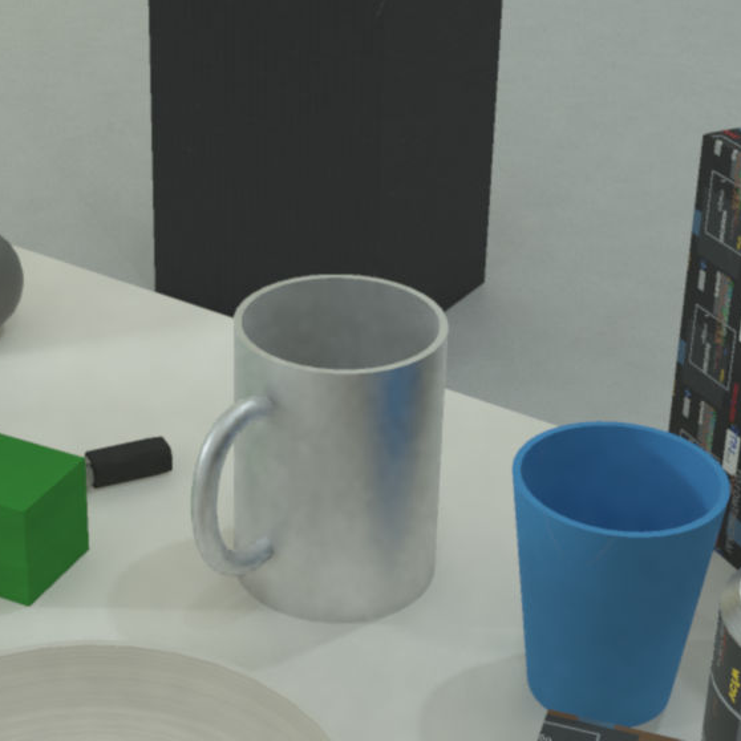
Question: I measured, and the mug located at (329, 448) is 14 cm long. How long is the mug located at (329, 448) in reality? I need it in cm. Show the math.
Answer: True span ≈ 14.0 cm (your figure)
No estimate is needed, so the answer is 14.0 cm.
